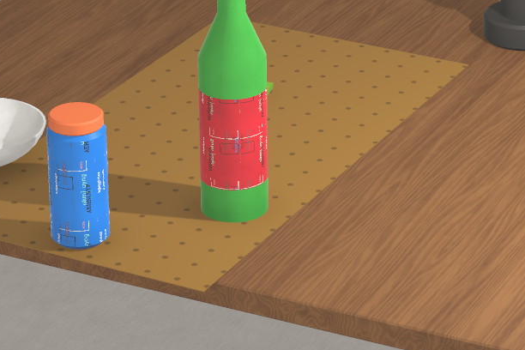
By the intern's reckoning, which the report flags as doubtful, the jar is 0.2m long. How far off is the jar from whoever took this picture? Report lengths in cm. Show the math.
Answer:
True size ≈ 15.9 cm
Edges: (75, 102), (81, 248)
Apparent size = √((81 − 75)² + (248 − 102)²) = 146 px
Focal length ≈ 2520 px
Depth = focal length × true size ÷ apparent size = 2520 × 15.9 ÷ 146 = 274.4 cm
